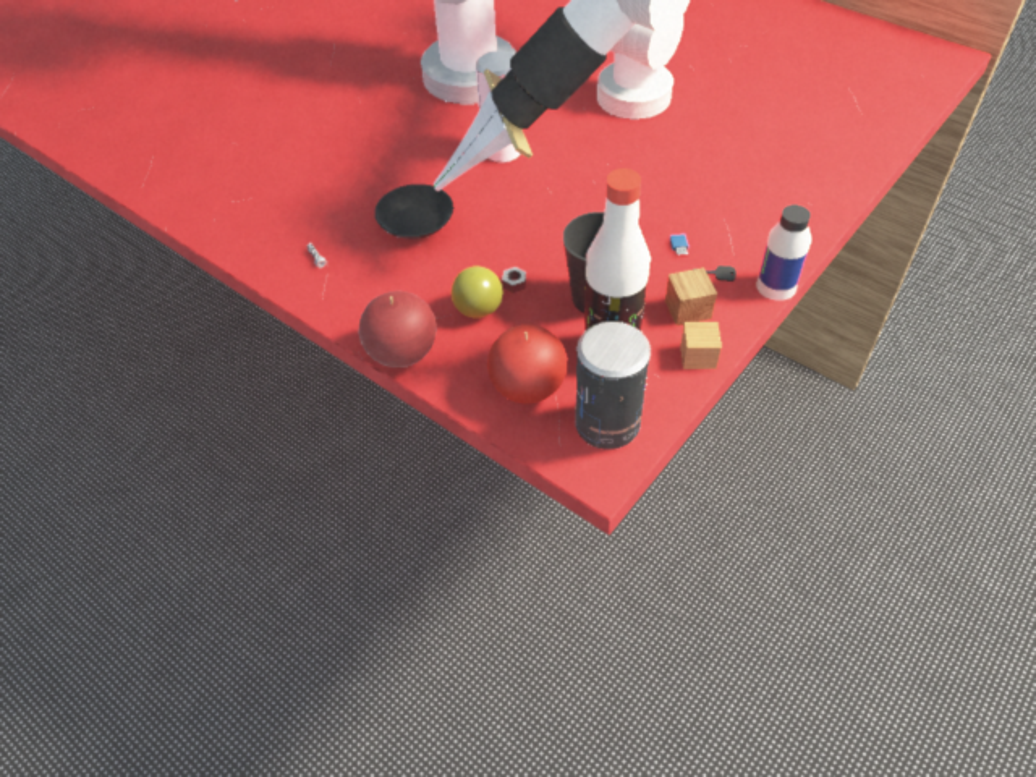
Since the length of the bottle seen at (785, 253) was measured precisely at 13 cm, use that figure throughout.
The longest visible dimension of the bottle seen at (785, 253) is 13 cm.
